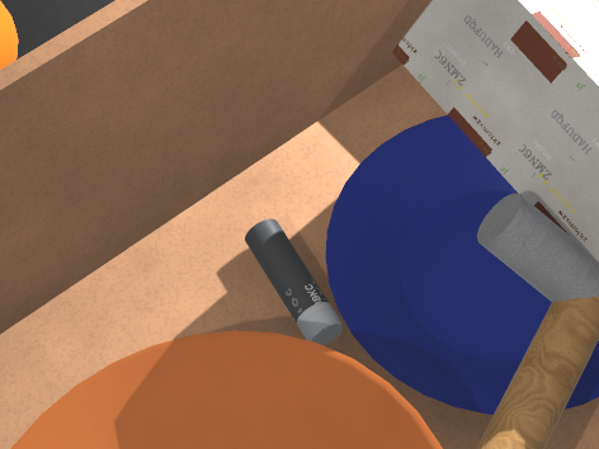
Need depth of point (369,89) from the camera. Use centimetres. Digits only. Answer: 82.1
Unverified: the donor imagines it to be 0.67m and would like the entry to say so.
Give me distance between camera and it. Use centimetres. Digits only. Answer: 82.1
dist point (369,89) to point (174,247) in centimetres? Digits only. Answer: 13.7
